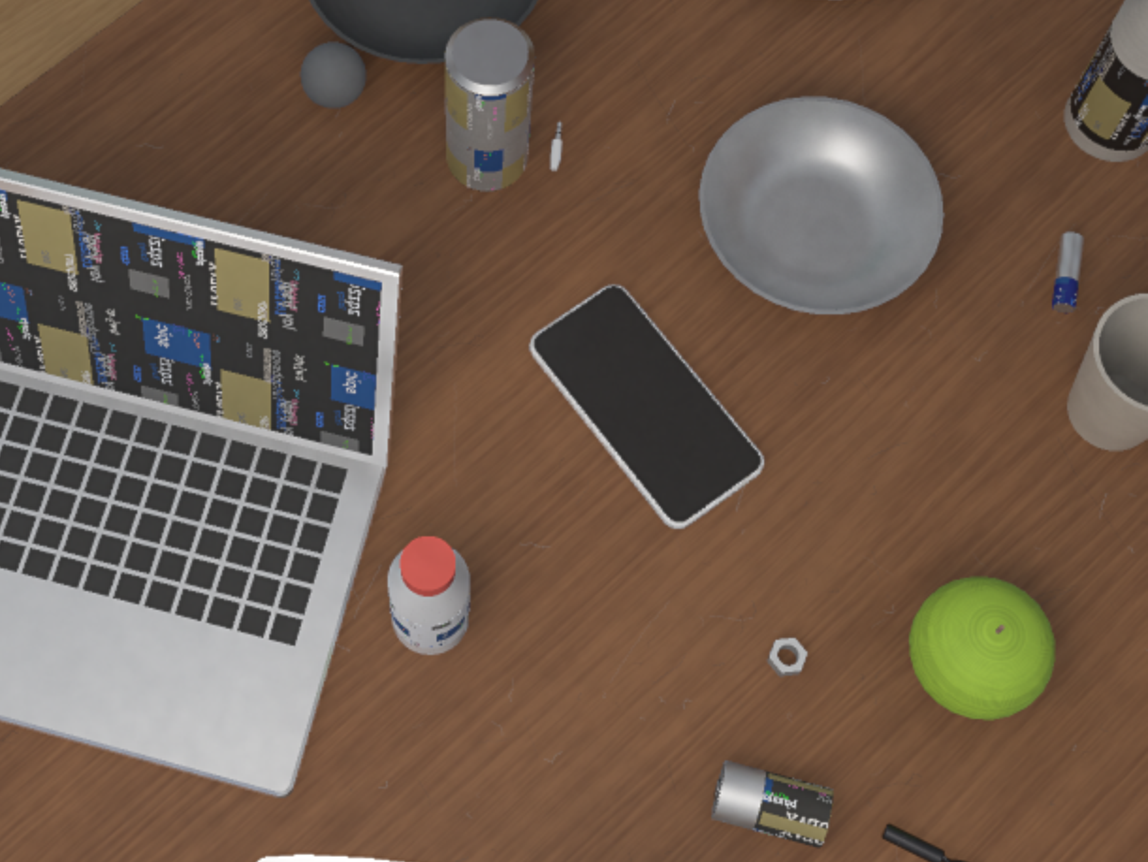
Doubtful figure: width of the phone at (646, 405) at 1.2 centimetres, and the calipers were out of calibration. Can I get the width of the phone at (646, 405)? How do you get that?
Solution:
Depth ≈ 122.1 cm
Opposite edges: (601, 440), (691, 368)
Apparent size = √((691 - 601)² + (440 - 368)²) = 115 px
Focal length ≈ 2000 px
Physical size = depth × apparent size / focal length = 122.1 × 115 / 2000 = 7.0 cm
